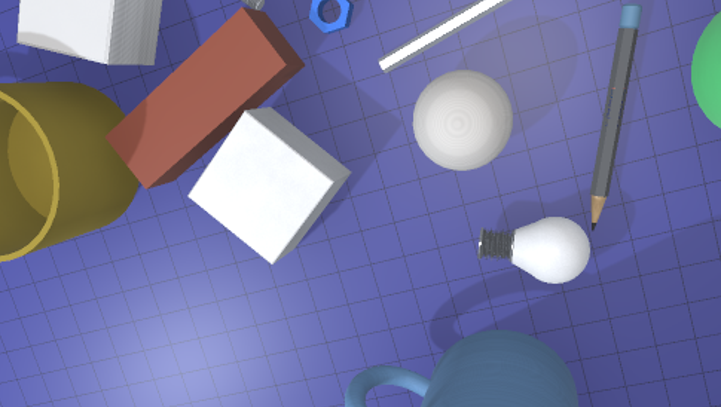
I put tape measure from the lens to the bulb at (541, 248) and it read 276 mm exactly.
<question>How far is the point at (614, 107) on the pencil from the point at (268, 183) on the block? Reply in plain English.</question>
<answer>It comes to 130 mm.</answer>
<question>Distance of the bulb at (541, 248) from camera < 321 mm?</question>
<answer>yes</answer>
